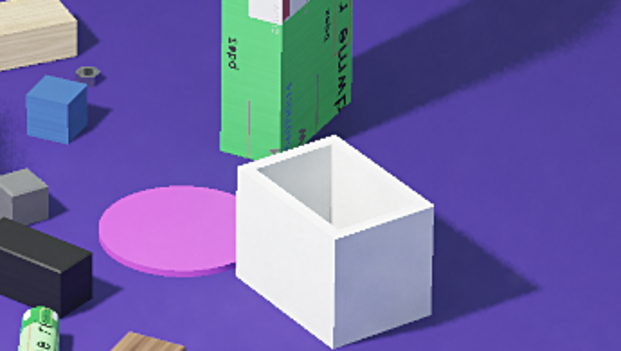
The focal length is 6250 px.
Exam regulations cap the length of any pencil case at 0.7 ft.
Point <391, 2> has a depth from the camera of 12 ft.
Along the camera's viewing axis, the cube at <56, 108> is 12 ft out.
